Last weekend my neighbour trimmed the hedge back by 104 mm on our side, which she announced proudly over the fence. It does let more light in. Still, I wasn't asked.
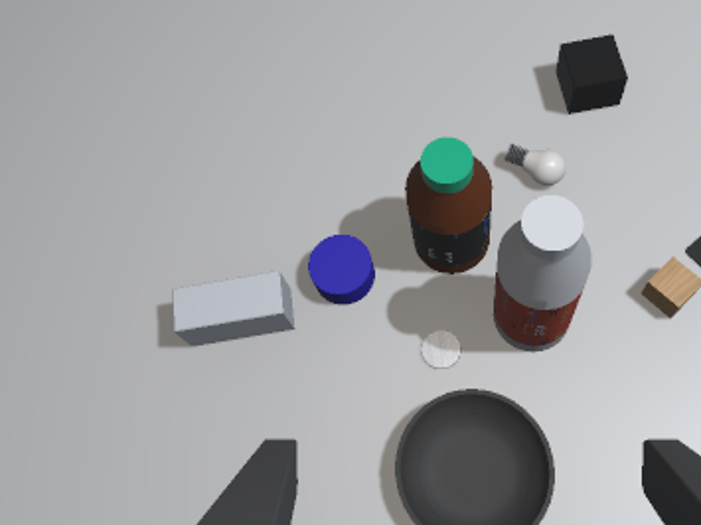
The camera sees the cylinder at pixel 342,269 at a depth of 540 mm.
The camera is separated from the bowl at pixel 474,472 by 502 mm.
